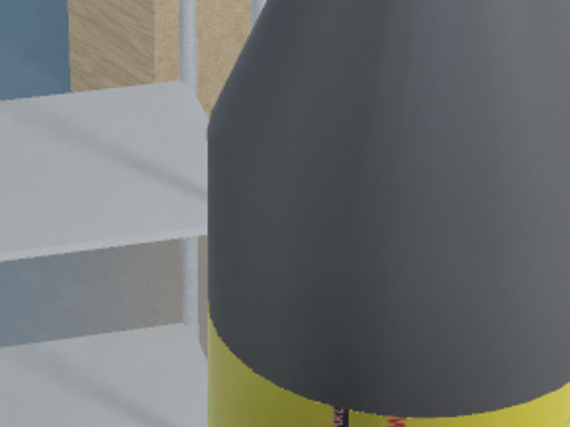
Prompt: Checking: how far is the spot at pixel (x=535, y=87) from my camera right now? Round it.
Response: 16in

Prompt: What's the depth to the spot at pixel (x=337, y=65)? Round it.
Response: 16in

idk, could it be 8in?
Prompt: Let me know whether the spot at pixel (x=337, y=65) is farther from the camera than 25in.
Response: No

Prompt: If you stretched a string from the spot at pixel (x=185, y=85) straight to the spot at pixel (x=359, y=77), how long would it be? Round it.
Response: 43in

